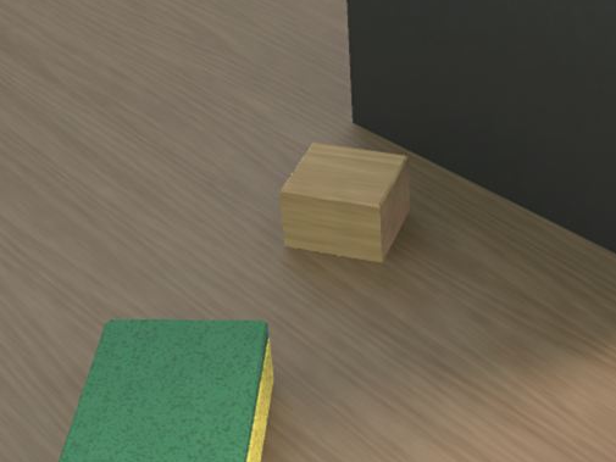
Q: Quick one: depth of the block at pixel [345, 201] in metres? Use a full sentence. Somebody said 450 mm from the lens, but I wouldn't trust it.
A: The z-distance from the camera to the block at pixel [345, 201] is 0.501 meters.
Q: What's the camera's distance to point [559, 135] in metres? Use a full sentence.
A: The camera is separated from point [559, 135] by 0.504 meters.
